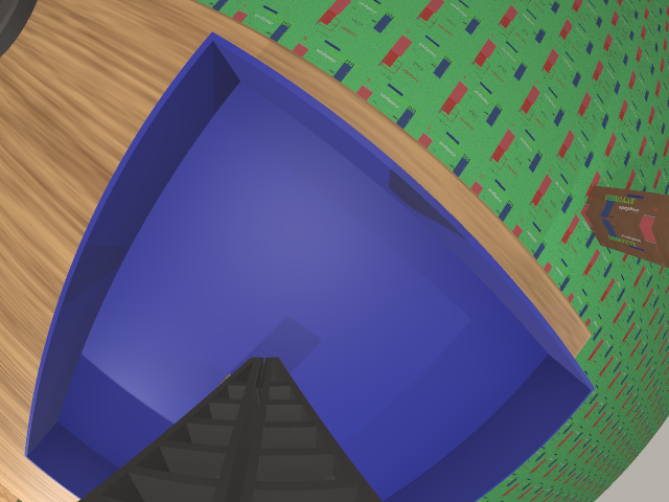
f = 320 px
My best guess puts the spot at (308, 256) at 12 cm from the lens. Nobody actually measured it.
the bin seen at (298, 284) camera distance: 15.6 cm
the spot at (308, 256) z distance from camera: 15.3 cm
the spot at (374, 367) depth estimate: 17.1 cm
